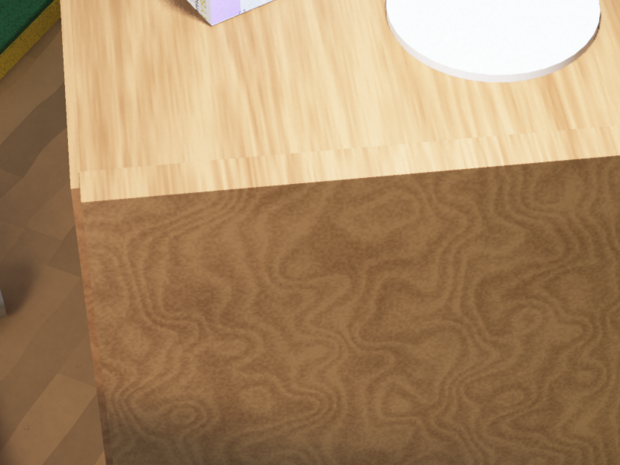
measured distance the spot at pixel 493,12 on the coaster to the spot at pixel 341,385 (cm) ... 16.4
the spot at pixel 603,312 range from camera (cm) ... 79.3
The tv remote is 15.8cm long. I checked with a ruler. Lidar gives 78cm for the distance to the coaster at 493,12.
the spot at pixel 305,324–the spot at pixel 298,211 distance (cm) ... 6.4
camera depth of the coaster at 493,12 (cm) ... 78
